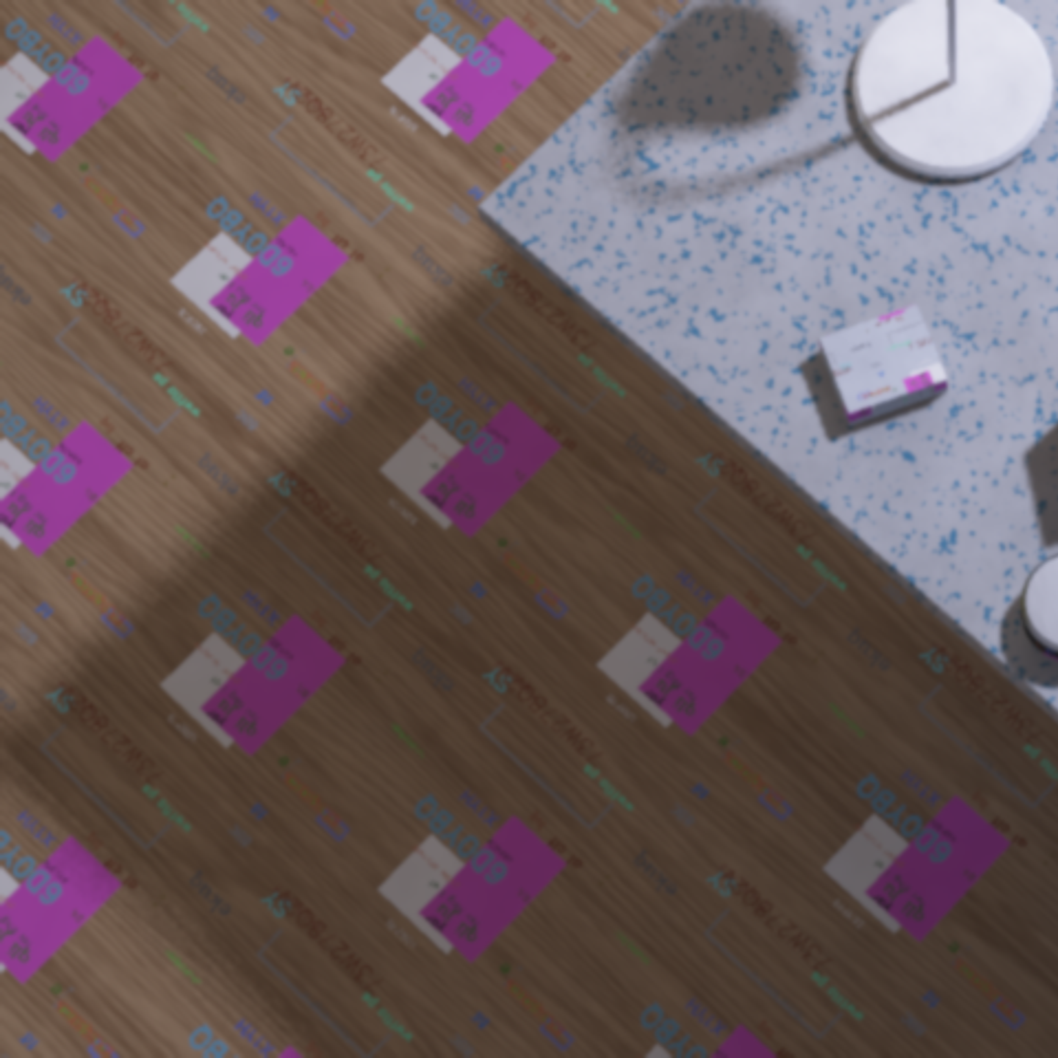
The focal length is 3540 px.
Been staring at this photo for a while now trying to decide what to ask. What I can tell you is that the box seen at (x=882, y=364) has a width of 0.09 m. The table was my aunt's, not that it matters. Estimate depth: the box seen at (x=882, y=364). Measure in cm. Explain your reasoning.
True span: about 9.0 cm (as stated)
Edge pixels: (834, 382), (933, 346)
Span in pixels = sqrt((933 - 834)^2 + (382 - 346)^2) = 105 px
Depth = focal length * true span / span in pixels = 3540 * 9.0 / 105 = 303.4 cm
